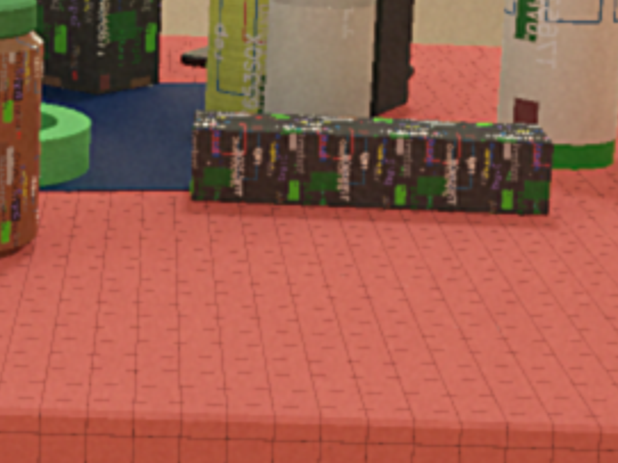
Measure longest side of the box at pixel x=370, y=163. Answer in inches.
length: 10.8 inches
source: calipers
10.8 inches
